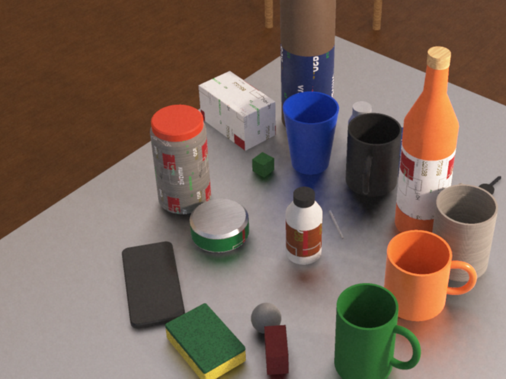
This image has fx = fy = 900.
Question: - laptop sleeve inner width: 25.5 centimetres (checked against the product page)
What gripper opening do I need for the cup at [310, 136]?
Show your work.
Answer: Distance from the camera ~ 139.0 cm
Opposite edges: (287, 136), (335, 129)
Apparent span = sqrt((335 - 287)**2 + (136 - 129)**2) = 49 px
Physical span = distance from the camera * apparent span / focal length = 139.0 * 49 / 900 = 7.6 cm
